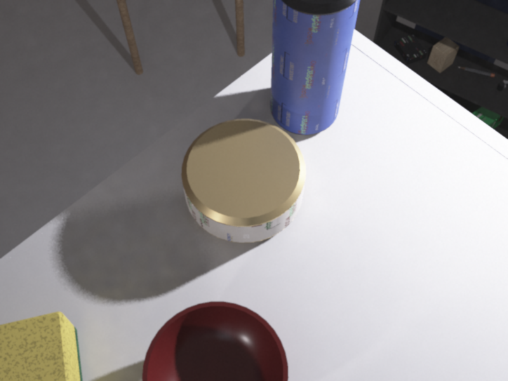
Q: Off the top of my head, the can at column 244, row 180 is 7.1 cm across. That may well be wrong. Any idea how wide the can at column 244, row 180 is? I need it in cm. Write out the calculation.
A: Distance from the camera ≈ 42.4 cm
Endpoints: (182, 180), (304, 180)
Size in the image = 304 - 182 = 122 px
Focal length ≈ 630 px
Physical size = distance from the camera · size in the image / focal length = 42.4 · 122 / 630 = 8.2 cm
